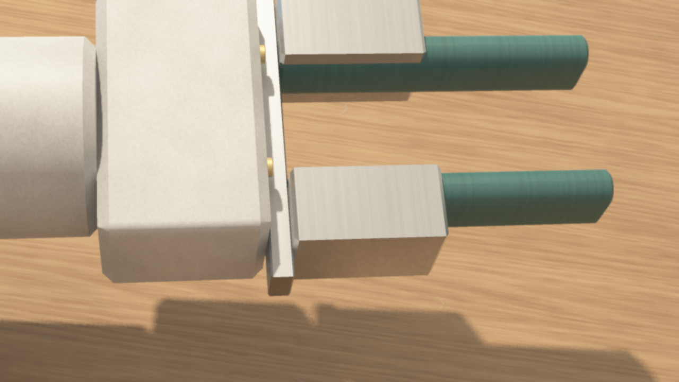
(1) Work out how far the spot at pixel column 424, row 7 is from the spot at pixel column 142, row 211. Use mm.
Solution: about 294 millimetres
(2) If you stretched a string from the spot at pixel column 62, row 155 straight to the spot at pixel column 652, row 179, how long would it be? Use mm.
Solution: about 270 millimetres
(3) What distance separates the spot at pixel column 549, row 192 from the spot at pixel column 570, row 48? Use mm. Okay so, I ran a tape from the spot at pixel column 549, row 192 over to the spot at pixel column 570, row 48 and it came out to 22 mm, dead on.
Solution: 22 millimetres
